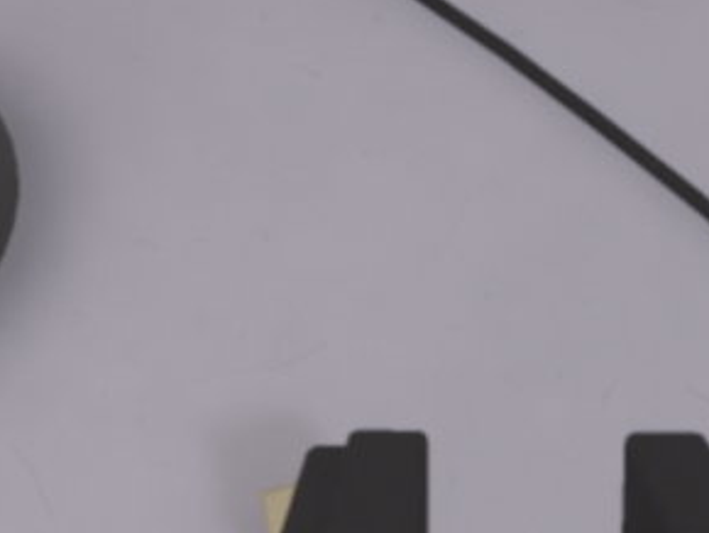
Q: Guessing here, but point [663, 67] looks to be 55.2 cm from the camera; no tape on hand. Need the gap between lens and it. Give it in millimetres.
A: about 341 millimetres
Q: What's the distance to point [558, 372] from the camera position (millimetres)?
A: about 313 millimetres
